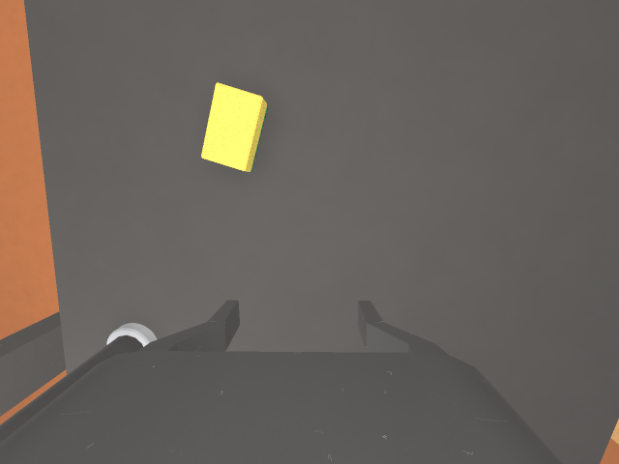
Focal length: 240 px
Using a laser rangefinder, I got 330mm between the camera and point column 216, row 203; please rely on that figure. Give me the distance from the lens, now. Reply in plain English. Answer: The camera is separated from point column 216, row 203 by 330mm.
